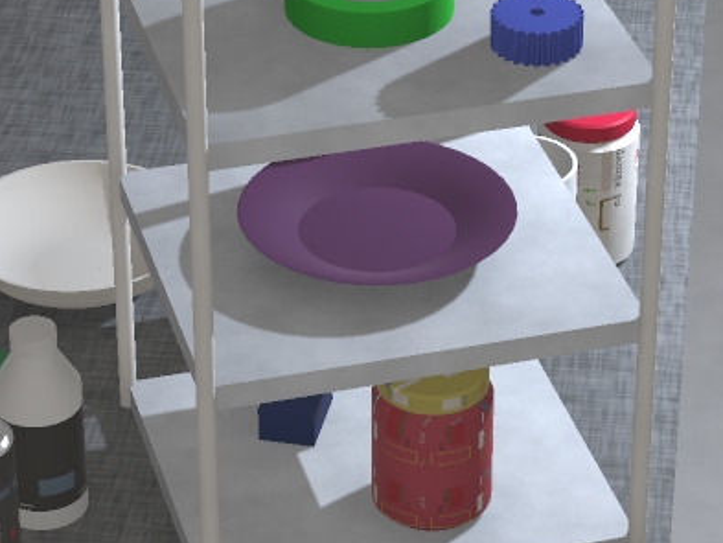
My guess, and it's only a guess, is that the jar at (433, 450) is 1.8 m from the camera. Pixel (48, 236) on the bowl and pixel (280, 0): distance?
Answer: 0.48 m
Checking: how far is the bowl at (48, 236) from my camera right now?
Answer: 2.4 m
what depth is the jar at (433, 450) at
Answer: 2.04 m
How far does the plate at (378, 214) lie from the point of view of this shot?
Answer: 2.08 m
